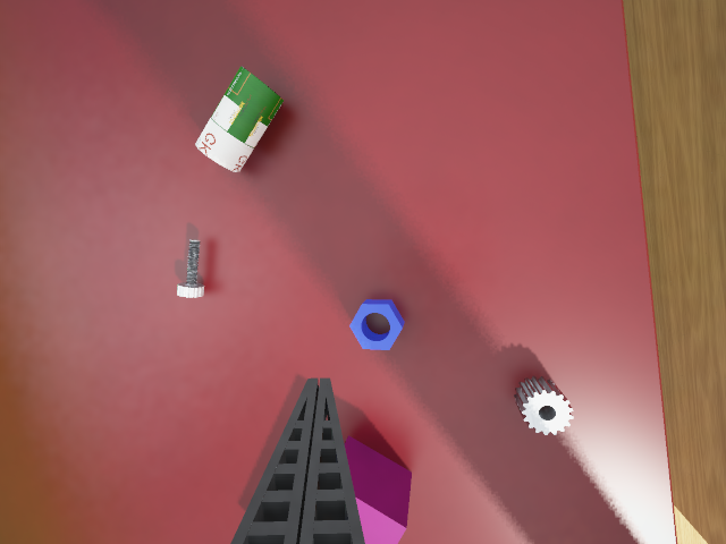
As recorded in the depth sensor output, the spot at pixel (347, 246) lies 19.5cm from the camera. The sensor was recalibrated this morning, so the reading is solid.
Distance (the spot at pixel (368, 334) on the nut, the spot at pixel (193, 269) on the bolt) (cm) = 11.5
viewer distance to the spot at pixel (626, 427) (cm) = 17.5
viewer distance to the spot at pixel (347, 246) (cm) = 19.5
